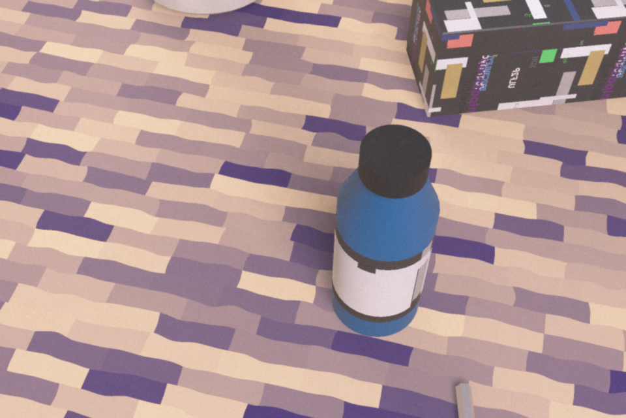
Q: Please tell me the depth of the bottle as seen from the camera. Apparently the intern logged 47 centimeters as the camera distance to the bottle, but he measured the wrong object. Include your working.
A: Actual span ≈ 4.4 cm
Edges: (335, 227), (434, 234)
Span in pixels = √((434 − 335)² + (234 − 227)²) = 99 px
Focal length ≈ 810 px
Depth = focal length × actual span / span in pixels = 810 × 4.4 / 99 = 36.0 cm
